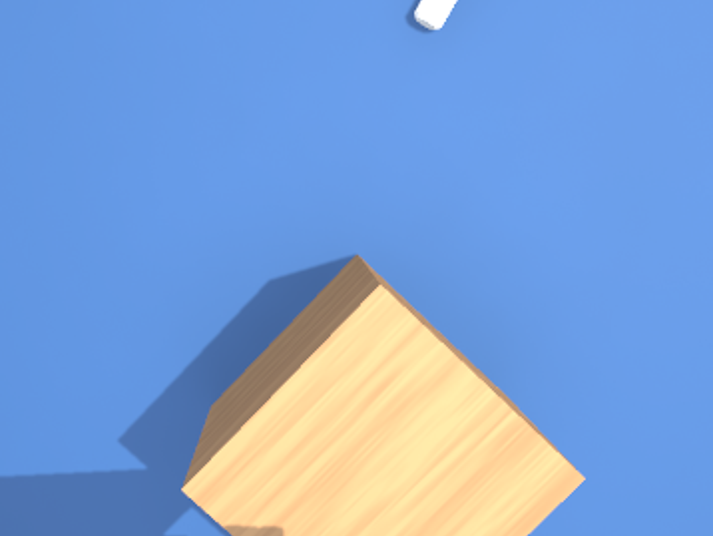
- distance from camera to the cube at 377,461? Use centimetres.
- 15.5 centimeters
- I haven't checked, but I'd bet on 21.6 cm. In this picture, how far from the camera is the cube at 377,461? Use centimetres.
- 15.5 centimeters
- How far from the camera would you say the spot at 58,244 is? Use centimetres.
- 20 centimeters
